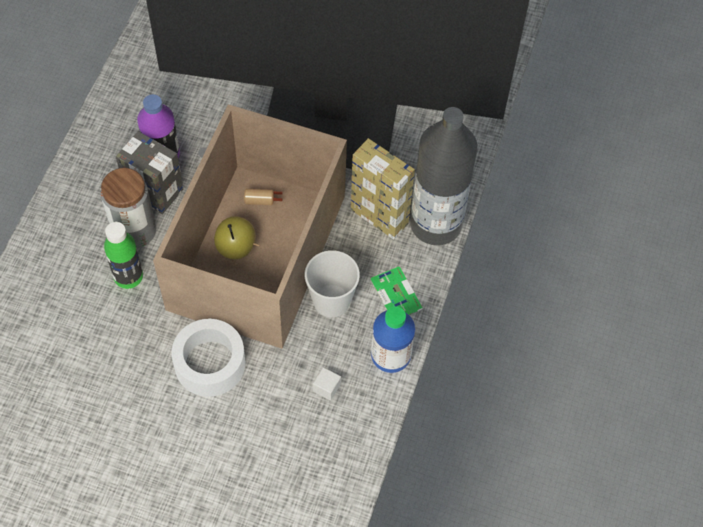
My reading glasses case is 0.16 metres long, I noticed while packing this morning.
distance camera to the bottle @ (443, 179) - 1.9 metres
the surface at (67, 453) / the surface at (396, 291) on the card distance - 0.6 metres
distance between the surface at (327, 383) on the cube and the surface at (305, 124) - 0.5 metres
